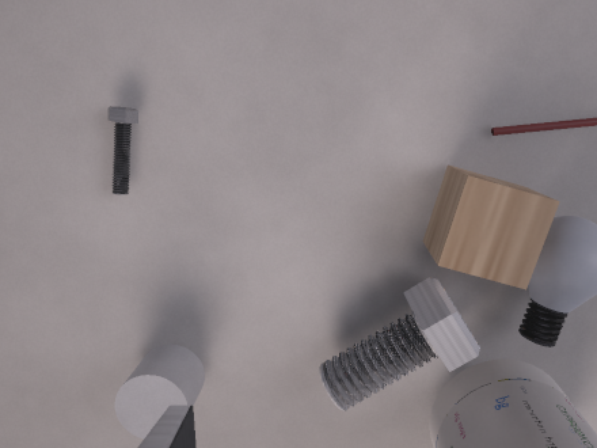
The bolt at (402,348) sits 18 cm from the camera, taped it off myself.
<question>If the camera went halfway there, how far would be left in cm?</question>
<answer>9 cm.</answer>
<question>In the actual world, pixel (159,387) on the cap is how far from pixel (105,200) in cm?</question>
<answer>7.3 cm.</answer>
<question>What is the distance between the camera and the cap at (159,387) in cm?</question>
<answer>18.9 cm.</answer>
